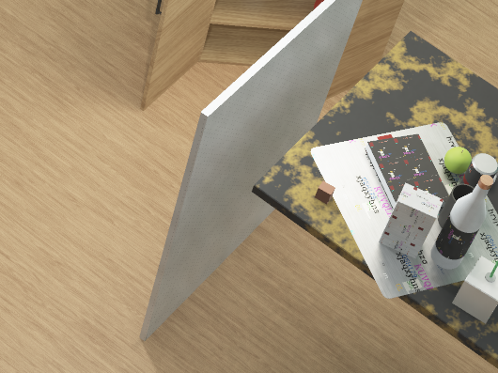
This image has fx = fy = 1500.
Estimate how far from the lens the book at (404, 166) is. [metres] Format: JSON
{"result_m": 3.65}
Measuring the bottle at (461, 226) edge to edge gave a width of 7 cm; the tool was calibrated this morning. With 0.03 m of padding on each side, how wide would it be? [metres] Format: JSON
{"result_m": 0.13}
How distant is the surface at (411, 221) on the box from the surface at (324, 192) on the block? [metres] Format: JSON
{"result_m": 0.22}
